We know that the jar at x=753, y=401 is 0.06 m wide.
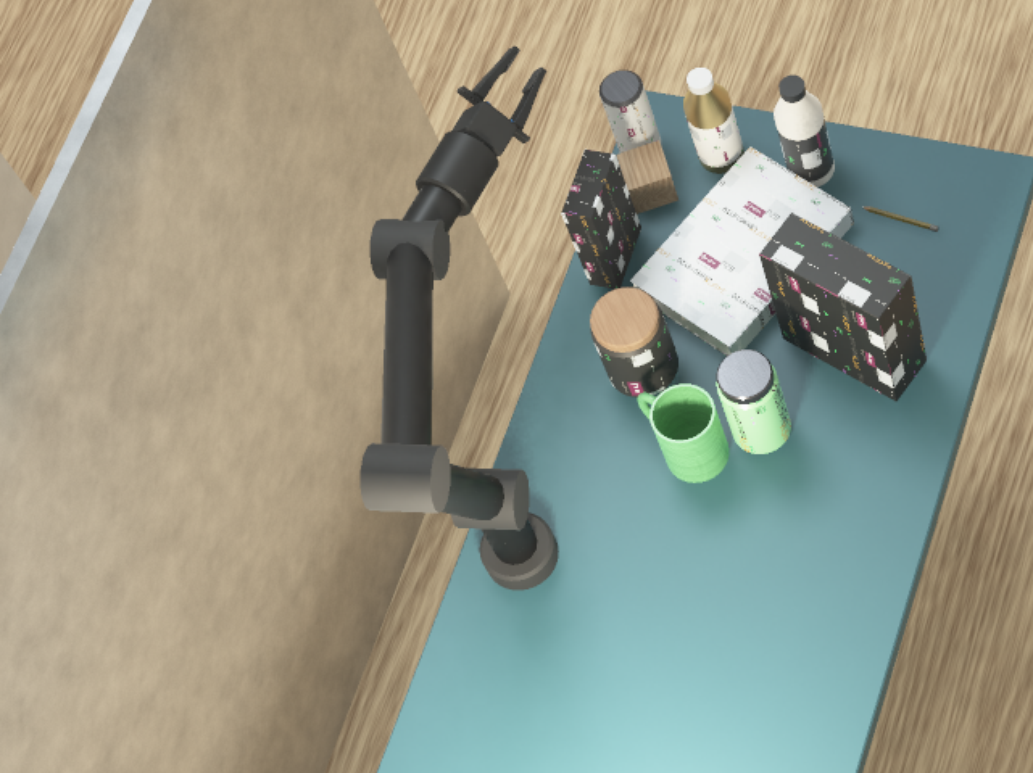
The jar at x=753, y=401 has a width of 0.06 m.
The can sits 2.81 m from the camera.
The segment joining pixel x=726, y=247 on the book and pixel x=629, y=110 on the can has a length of 0.19 m.
